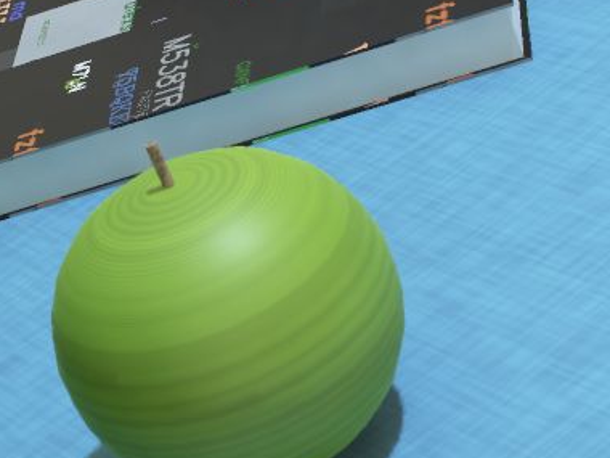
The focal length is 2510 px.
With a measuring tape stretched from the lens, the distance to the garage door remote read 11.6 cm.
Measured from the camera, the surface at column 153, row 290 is 49.1 cm away.
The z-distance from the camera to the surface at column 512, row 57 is 65 cm.
